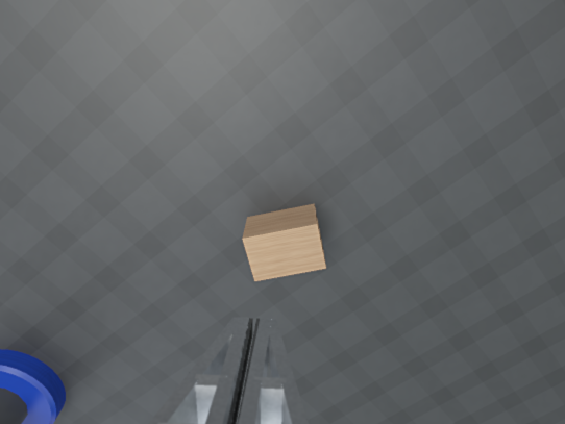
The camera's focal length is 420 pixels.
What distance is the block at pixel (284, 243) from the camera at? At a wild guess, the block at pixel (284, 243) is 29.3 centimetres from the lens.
27.7 centimetres
